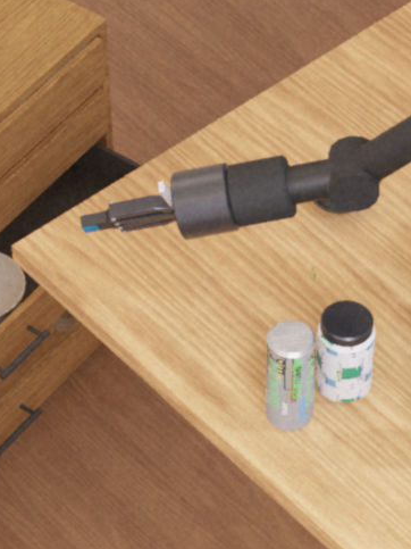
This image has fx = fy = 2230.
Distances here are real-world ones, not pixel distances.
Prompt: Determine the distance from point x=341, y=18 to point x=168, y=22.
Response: 0.33 metres.

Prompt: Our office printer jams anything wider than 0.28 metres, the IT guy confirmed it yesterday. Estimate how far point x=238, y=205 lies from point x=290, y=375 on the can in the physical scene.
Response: 0.19 metres.

